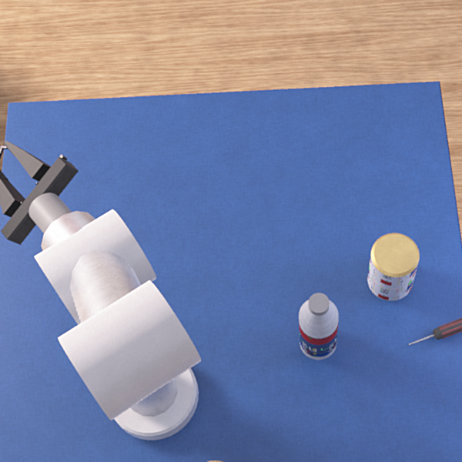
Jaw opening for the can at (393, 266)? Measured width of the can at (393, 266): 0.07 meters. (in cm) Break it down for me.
Real size = 7.0 cm (your figure)
No estimate is needed, so the answer is 7.0 cm.
